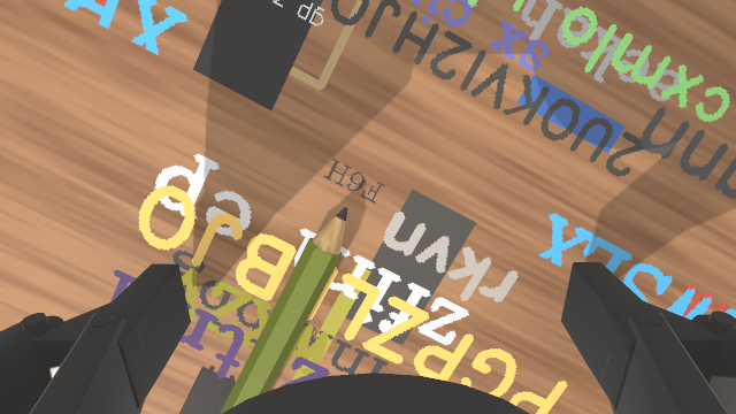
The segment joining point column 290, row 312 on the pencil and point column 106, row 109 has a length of 7.8 cm.
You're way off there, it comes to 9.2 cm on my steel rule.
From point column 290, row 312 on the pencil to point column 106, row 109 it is 9.2 cm.
